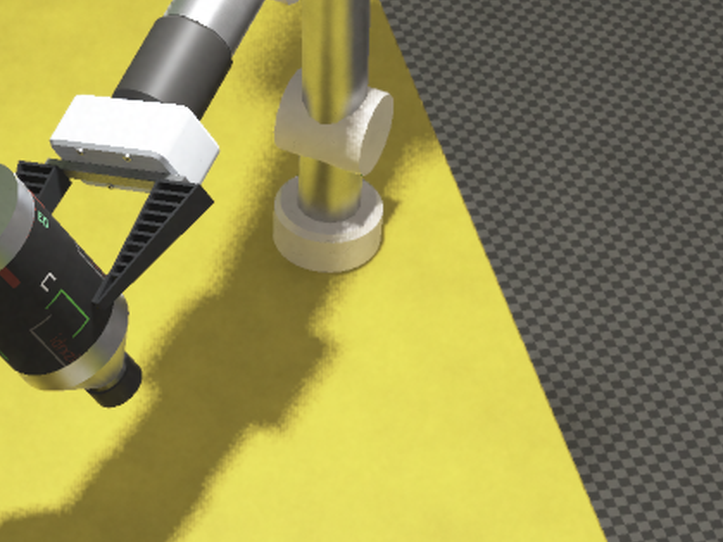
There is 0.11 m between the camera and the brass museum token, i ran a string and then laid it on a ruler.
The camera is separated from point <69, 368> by 1.3 m.
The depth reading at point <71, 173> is 1.36 m.
